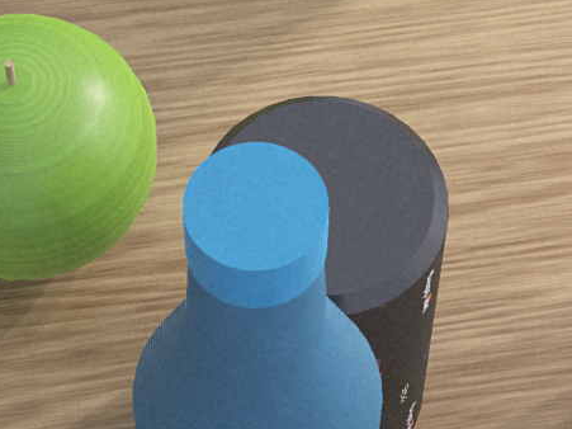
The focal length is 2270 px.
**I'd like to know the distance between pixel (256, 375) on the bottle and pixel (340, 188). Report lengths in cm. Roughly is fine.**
10 cm or so.

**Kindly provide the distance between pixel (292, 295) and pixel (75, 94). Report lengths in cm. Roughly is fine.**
approx 21 cm

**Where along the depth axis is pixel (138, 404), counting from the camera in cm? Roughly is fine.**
Maybe 54 cm.

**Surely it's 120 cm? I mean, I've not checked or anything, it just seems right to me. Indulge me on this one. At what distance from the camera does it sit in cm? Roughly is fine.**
About 54 cm from the camera.

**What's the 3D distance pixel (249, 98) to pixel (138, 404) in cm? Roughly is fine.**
Roughly 22 cm.

